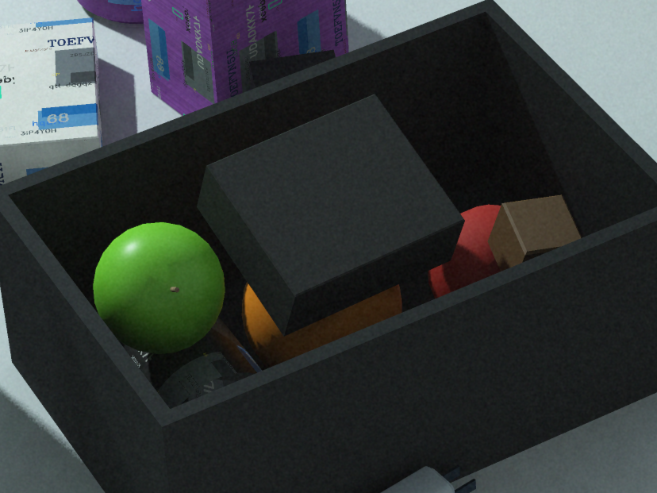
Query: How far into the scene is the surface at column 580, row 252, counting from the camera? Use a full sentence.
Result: The camera is 1.63 metres from the surface at column 580, row 252.
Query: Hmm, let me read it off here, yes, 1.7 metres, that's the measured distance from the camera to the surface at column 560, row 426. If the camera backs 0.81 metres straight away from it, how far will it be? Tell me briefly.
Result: It works out to 2.51 metres.
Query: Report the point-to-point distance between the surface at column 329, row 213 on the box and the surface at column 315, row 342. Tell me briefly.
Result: I get 0.07 metres.
